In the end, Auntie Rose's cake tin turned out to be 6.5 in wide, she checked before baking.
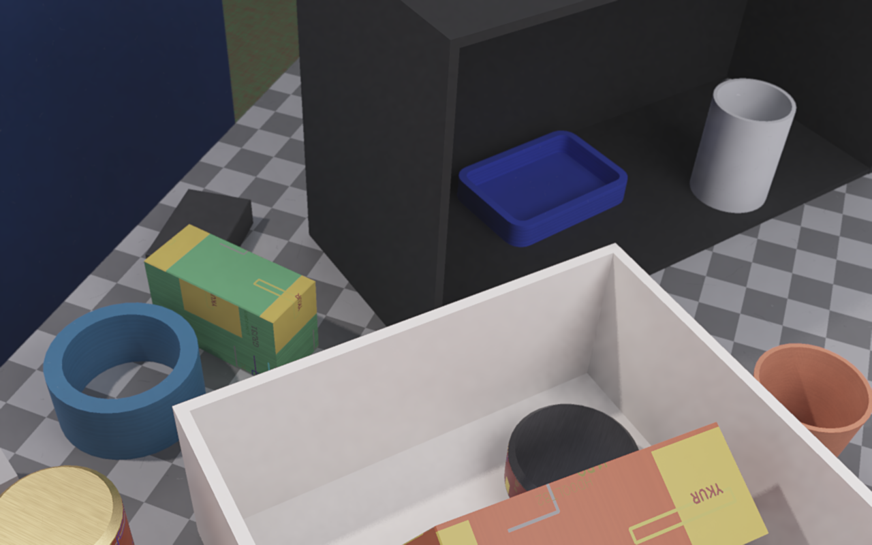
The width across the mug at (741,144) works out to 2.6 in.
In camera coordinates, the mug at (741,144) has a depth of 32.7 in.
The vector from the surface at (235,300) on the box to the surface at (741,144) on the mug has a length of 17 in.
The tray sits 34.9 in from the camera.
